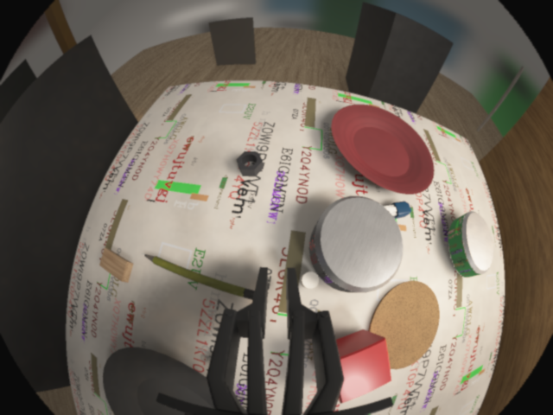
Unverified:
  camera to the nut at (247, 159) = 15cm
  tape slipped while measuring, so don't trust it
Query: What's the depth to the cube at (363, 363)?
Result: 9.2cm
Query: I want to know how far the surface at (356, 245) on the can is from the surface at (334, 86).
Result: 192.4cm
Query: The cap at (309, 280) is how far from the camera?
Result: 14.8cm
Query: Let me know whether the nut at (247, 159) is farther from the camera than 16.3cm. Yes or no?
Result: Yes
